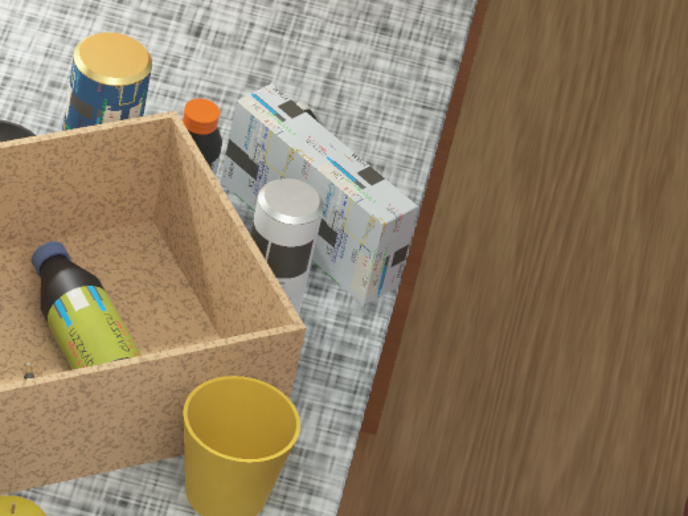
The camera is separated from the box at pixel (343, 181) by 2.93m.
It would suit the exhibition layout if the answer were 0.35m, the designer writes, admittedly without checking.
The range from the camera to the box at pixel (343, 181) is 2.93m.
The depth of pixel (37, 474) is 2.74m.
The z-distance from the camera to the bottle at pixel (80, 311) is 2.83m.
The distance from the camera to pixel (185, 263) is 2.94m.
